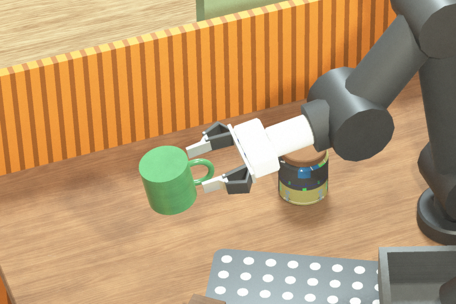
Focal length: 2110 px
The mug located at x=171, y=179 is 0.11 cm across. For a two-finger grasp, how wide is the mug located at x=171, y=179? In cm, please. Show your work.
0.11 cm can't be right, so I'll go by the picture.
Distance ≈ 333.0 cm
Endpoints: (142, 157), (196, 196)
Apparent span = √((196 - 142)² + (196 - 157)²) = 67 px
Physical span = distance · apparent span / focal length = 333.0 · 67 / 2110 = 10.6 cm
